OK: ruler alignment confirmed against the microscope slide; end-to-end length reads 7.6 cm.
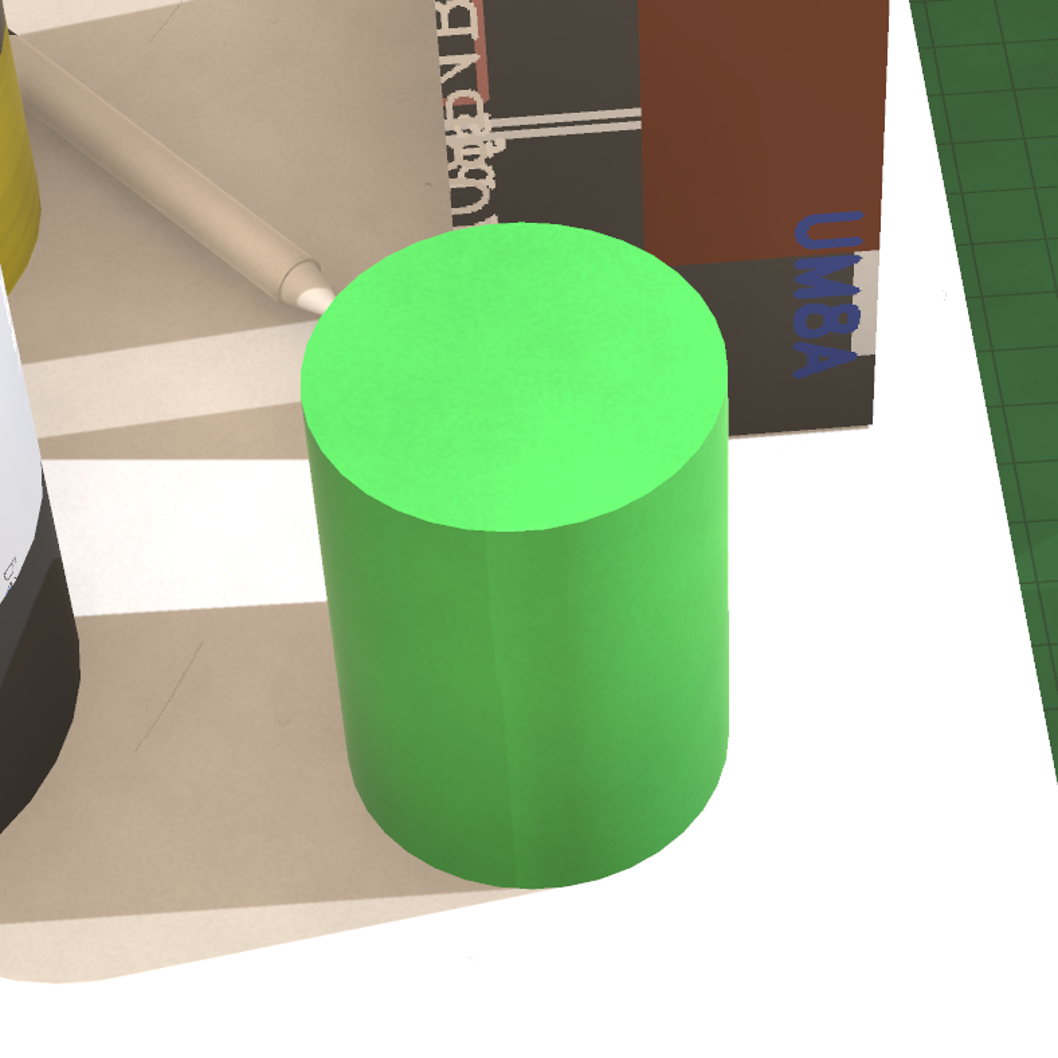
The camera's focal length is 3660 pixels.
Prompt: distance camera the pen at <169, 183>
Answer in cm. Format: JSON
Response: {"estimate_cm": 59.3}

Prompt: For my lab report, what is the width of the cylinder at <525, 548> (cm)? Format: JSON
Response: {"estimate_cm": 5.3}

